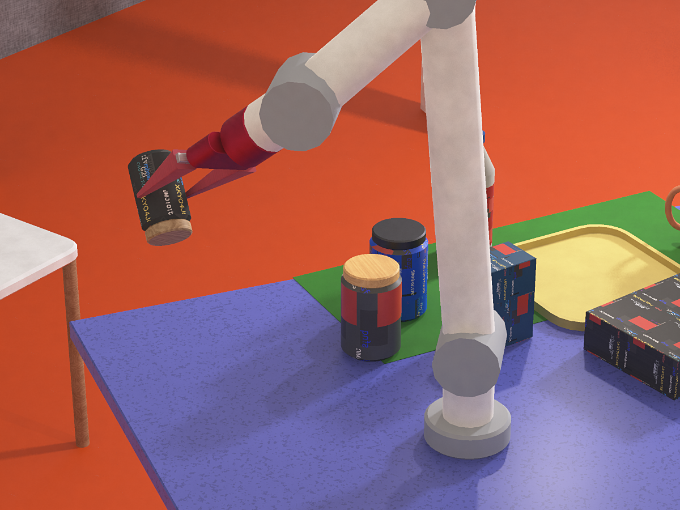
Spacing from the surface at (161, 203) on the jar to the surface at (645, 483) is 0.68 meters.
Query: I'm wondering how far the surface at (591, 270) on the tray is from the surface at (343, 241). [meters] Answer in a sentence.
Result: Measured in 3D, the distance from the surface at (591, 270) on the tray to the surface at (343, 241) is 1.96 meters.
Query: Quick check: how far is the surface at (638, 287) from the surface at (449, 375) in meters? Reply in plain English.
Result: Straight-line distance, the surface at (638, 287) to the surface at (449, 375): 0.54 meters.
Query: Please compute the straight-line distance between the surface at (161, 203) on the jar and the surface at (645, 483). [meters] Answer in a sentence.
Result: The 3D distance between the surface at (161, 203) on the jar and the surface at (645, 483) comes to 0.68 meters.
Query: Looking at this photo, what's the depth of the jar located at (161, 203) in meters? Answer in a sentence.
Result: Measured from the camera, the jar located at (161, 203) is 2.31 meters away.
